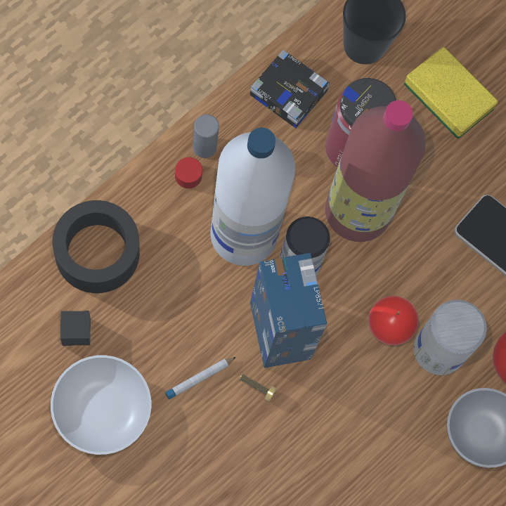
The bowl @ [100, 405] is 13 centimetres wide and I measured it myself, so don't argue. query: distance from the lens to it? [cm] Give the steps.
Physical size ≈ 13.0 cm (as stated)
Opposite edges: (50, 404), (150, 404)
Size in pixels = 150 - 50 = 100 px
Focal length ≈ 1340 px
Distance = focal length · physical size / size in pixels = 1340 · 13.0 / 100 = 174.2 cm
